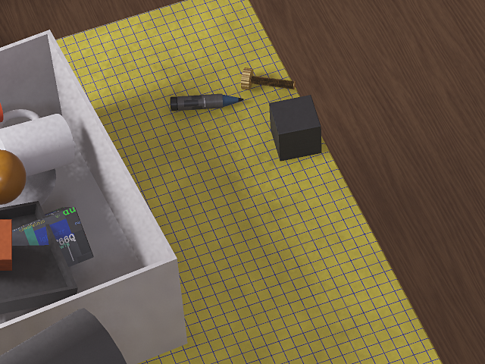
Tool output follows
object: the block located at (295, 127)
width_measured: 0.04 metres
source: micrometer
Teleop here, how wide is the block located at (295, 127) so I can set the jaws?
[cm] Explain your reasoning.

True size = 4.0 cm (from the question)
There's nothing to calculate: the width is 4.0 cm.
